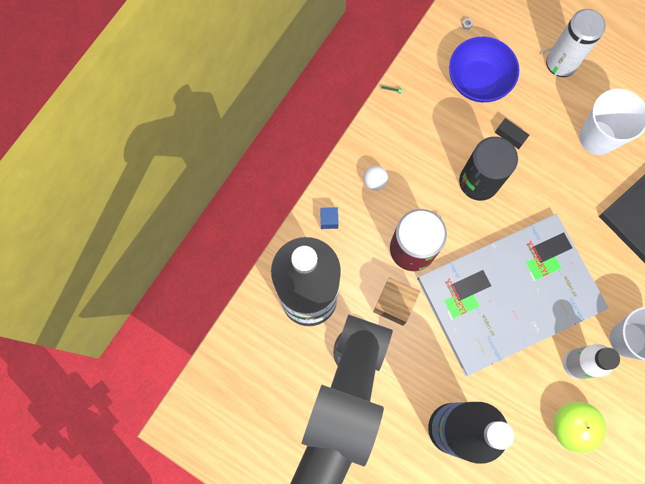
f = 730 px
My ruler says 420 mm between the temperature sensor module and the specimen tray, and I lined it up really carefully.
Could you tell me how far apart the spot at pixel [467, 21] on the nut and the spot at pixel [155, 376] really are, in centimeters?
109.1 centimeters
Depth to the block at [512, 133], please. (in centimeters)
118.5 centimeters
